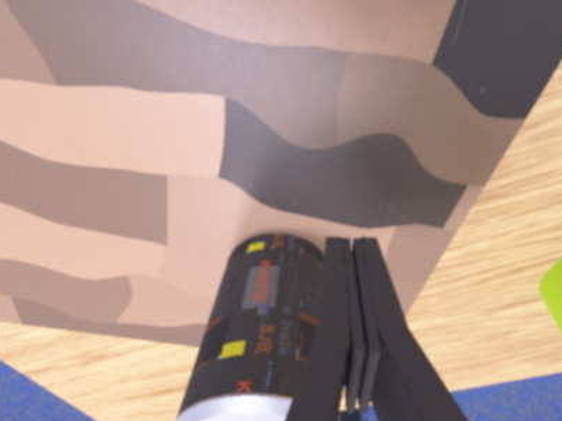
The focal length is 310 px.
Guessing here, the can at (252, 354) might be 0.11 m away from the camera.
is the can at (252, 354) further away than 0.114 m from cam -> yes
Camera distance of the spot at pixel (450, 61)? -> Its depth is about 0.143 m.
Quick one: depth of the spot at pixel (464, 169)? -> That's 0.173 m.
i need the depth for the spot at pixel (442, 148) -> Estimated at 0.168 m.
